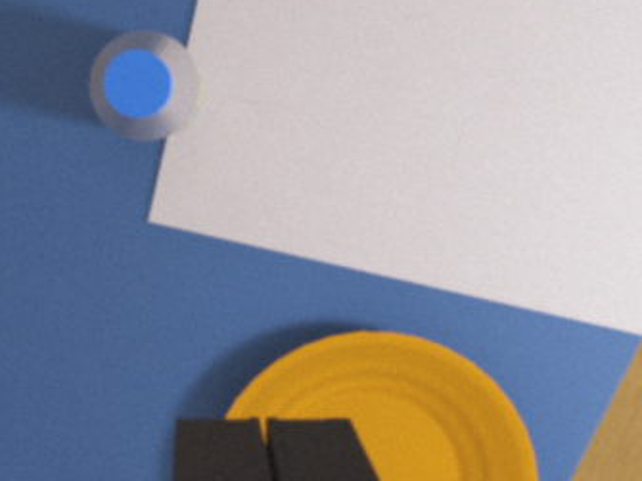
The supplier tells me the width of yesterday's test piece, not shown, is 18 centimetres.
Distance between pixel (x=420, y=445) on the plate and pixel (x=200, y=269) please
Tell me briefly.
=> It's about 17 centimetres.
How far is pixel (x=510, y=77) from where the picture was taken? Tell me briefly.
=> Its depth is about 50 centimetres.
